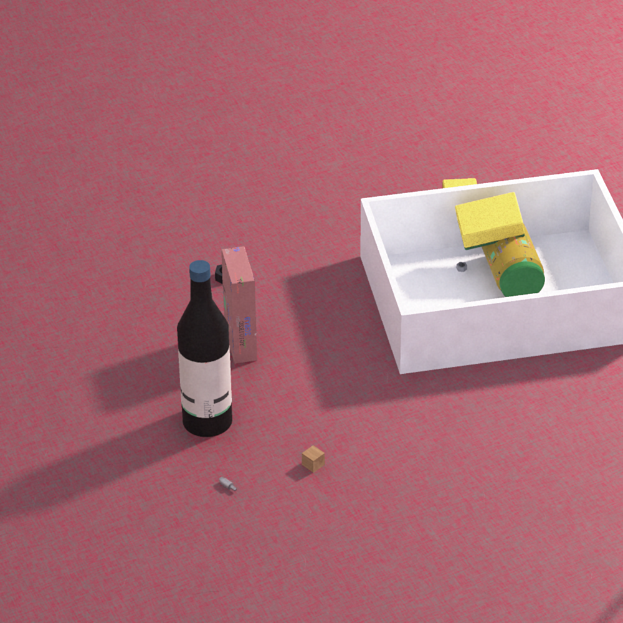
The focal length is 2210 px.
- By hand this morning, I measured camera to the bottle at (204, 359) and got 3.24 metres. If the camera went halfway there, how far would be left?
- 1.62 metres.
